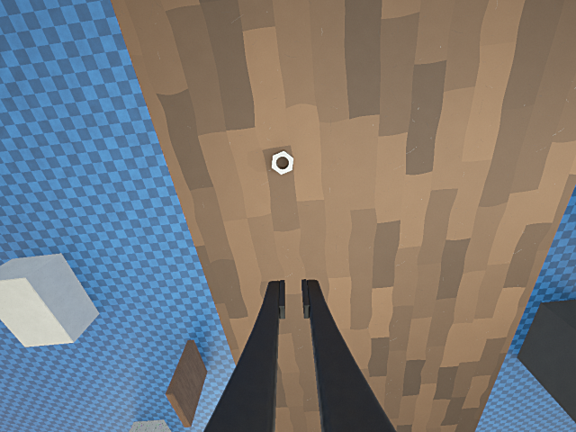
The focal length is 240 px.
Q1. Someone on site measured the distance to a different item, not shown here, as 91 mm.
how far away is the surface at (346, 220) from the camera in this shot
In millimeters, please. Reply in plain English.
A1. I'd say 439 mm.

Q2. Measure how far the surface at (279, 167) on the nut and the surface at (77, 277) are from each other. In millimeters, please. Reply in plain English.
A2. My estimate is 1751 mm.

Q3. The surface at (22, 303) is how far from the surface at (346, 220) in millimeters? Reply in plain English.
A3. My estimate is 1797 mm.

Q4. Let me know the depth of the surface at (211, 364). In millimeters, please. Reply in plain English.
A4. About 1848 mm.

